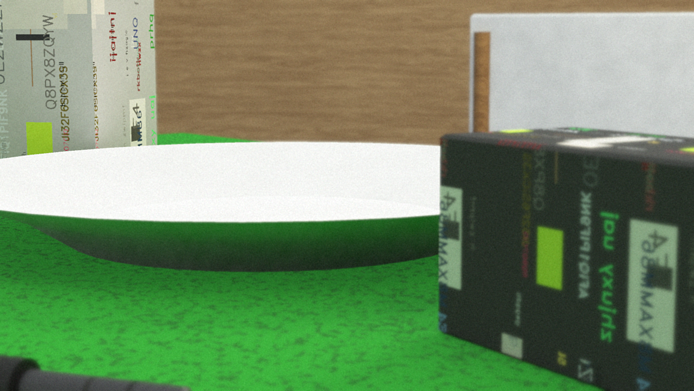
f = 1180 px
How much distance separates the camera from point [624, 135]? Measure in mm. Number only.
235
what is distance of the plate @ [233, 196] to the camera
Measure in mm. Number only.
429
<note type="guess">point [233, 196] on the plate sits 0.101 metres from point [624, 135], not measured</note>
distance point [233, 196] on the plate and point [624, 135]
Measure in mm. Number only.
218
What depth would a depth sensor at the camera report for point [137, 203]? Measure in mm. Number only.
408
